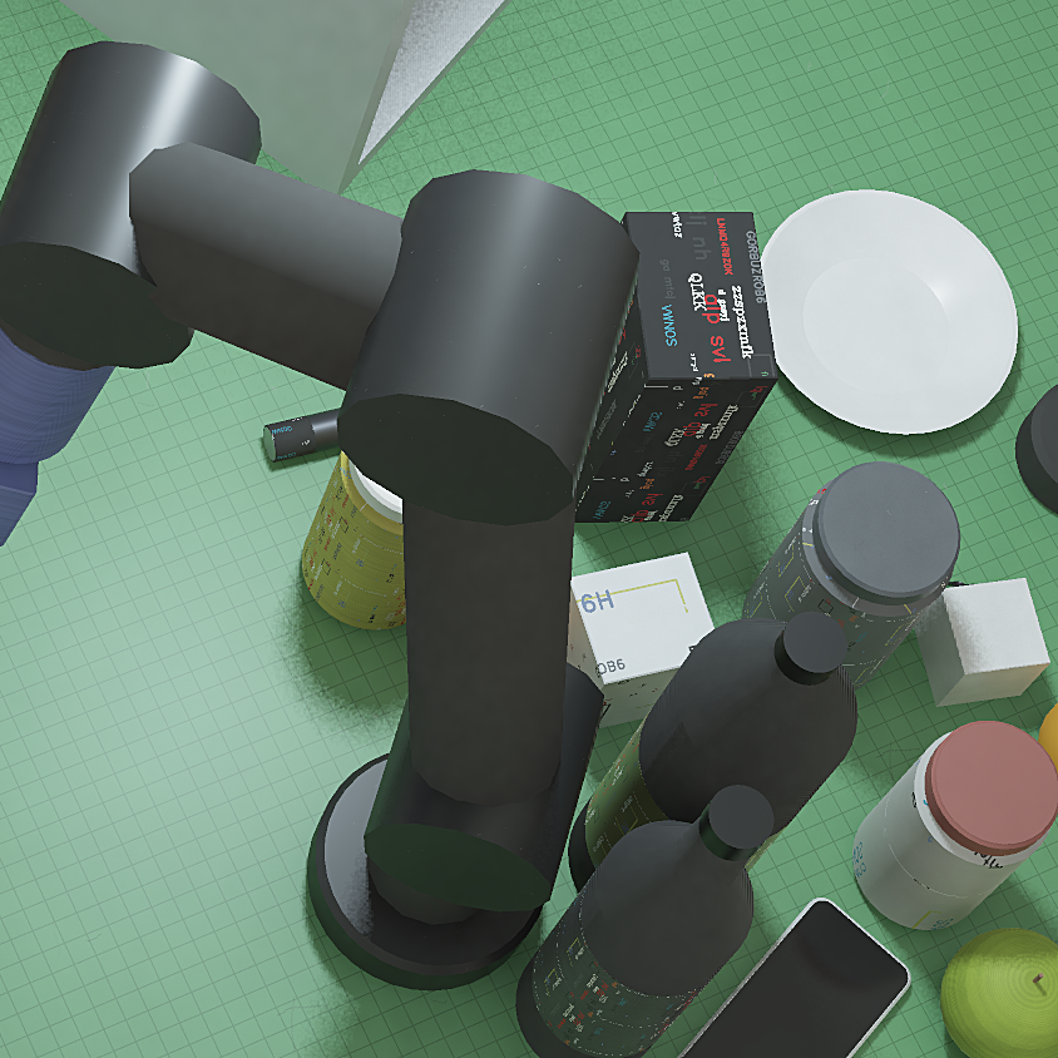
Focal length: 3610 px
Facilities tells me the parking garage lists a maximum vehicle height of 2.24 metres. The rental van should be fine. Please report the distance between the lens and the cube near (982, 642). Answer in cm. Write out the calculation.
Actual size ~ 6.8 cm
Opposite edges: (922, 658), (1039, 625)
Size in pixels = sqrt((1039 - 922)**2 + (658 - 625)**2) = 122 px
Depth = focal length * actual size / size in pixels = 3610 * 6.8 / 122 = 201.2 cm
